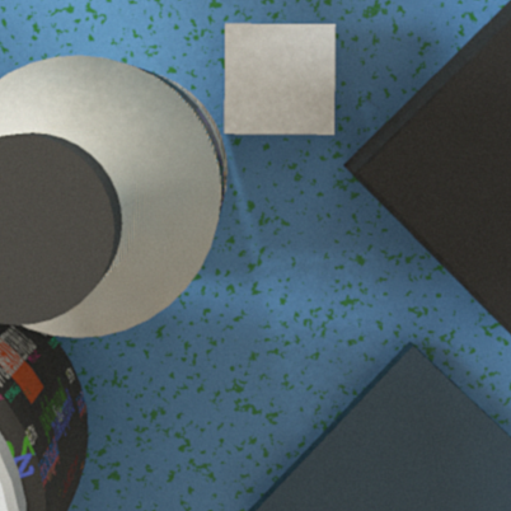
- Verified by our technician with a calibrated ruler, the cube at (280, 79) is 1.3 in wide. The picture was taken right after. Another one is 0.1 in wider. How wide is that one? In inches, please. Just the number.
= 1.4
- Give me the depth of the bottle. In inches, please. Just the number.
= 11.4
